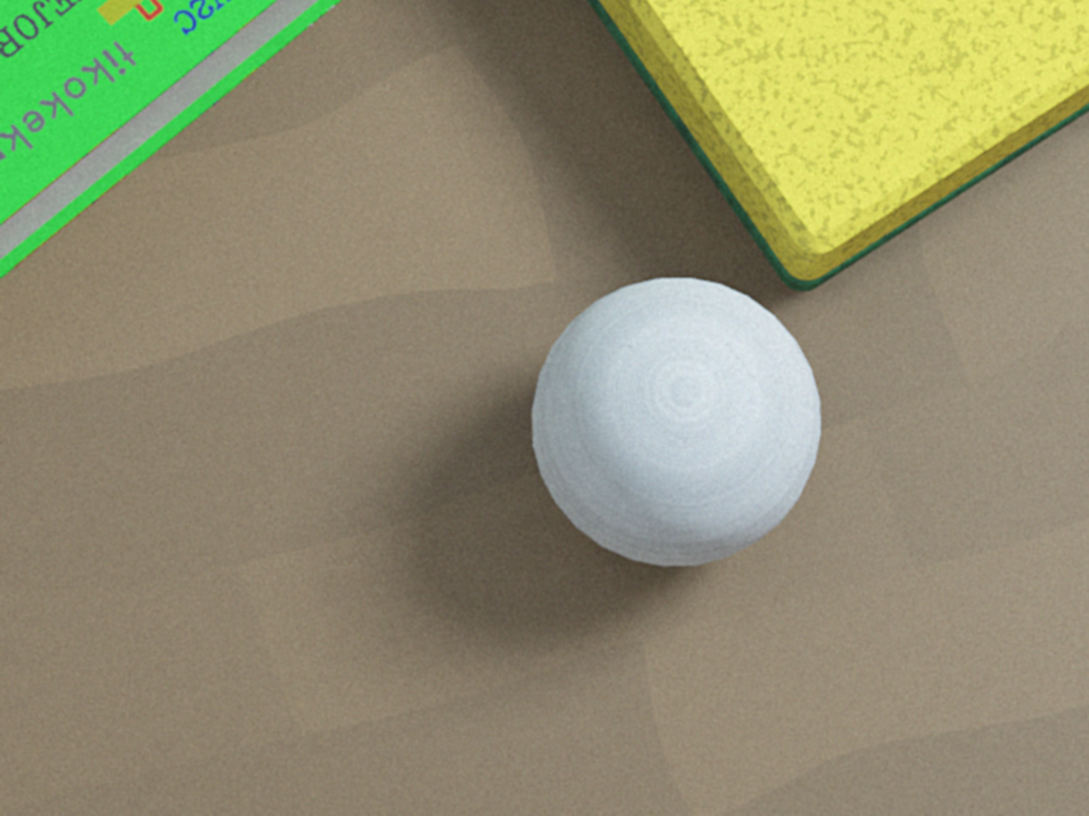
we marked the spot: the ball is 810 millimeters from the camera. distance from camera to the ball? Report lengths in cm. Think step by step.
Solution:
Depth = 81.0 cm (given)
There's nothing to calculate: the depth is 81.0 cm.
